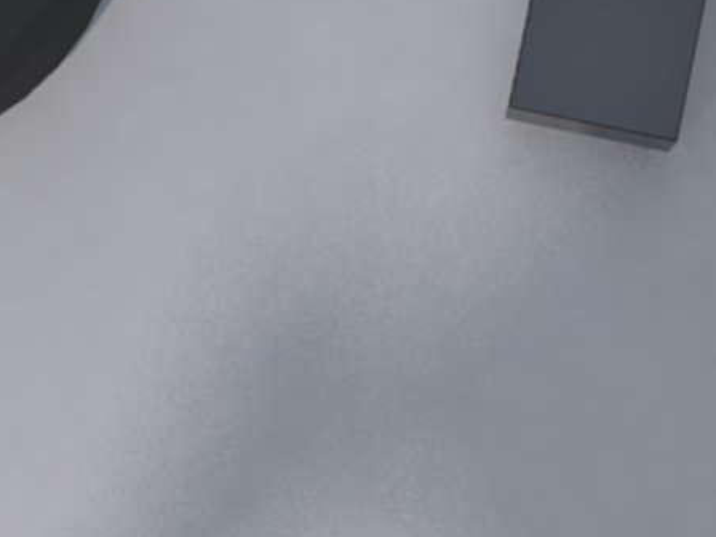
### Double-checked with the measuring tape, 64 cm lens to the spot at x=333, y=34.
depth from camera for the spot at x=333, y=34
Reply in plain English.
According to the information above, 64 cm.

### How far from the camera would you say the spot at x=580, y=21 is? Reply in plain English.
The depth is 61.5 cm.

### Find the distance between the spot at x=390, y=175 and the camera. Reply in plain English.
63.7 cm.

